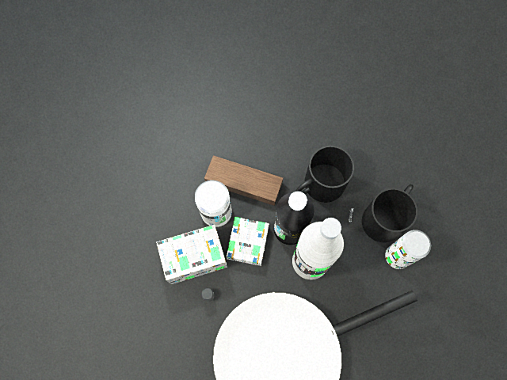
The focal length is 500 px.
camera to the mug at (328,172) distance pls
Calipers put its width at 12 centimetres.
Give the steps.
True span = 12.0 cm (as stated)
Edge pixels: (308, 165), (347, 183)
Span in pixels = √((347 - 308)² + (183 - 165)²) = 43 px
Distance = focal length · true span / span in pixels = 500 · 12.0 / 43 = 139.5 cm
